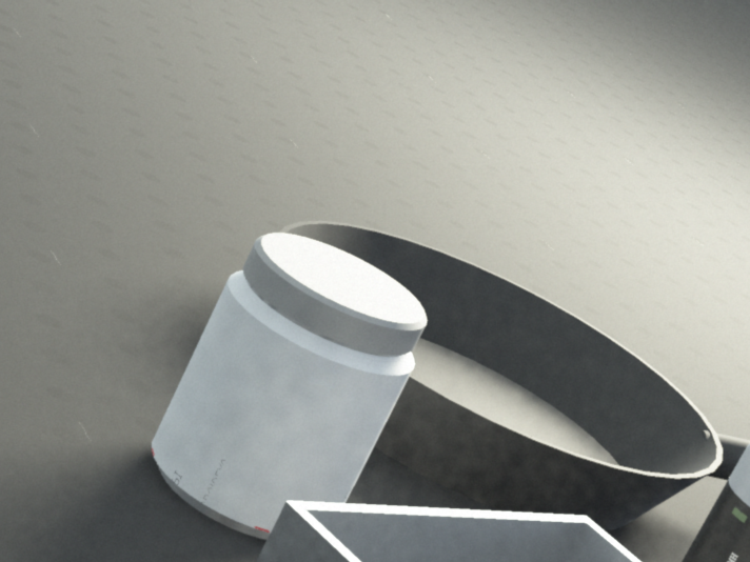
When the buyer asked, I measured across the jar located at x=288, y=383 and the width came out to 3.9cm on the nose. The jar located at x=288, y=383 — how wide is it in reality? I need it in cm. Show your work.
True size ≈ 3.9 cm (given)
There's nothing to calculate: the width is 3.9 cm.
